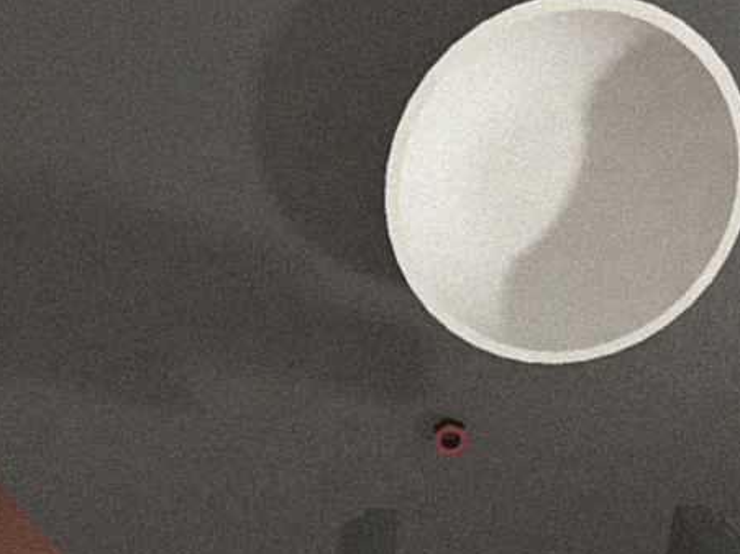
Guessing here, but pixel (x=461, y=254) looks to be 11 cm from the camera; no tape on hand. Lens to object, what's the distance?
14.1 cm

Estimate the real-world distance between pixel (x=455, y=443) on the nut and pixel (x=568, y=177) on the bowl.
8.7 cm

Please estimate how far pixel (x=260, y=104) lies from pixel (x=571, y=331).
9.9 cm

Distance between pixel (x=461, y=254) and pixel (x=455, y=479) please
7.8 cm

